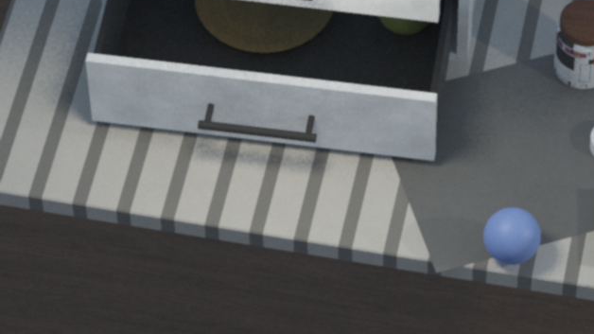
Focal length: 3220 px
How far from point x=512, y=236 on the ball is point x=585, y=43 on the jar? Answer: 0.27 meters.
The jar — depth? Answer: 3.87 meters.
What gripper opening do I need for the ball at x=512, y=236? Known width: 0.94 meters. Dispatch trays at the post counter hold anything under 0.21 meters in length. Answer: I think there's been a mix-up: it looks like 0.06 meters, not 0.94 meters.
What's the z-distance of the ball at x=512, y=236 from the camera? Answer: 3.73 meters.
